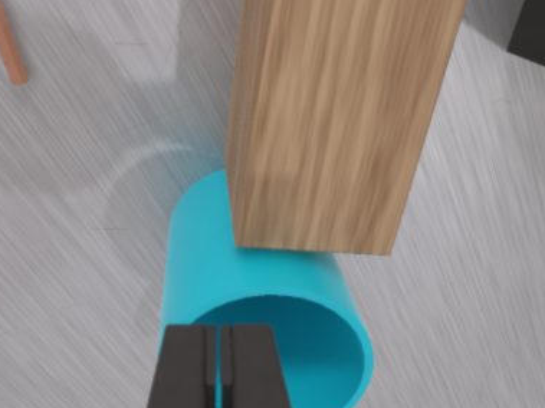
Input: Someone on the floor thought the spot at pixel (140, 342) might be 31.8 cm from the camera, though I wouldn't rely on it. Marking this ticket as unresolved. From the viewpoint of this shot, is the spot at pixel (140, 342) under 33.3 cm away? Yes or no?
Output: Yes
